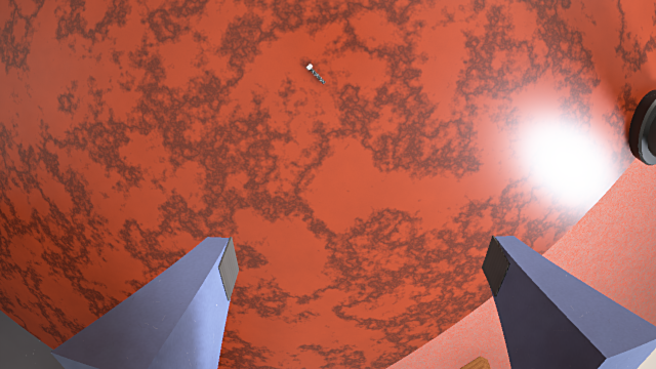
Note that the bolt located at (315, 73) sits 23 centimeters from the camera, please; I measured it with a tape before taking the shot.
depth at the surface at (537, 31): 21.3 centimeters
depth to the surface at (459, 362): 174.3 centimeters
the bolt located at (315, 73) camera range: 23 centimeters
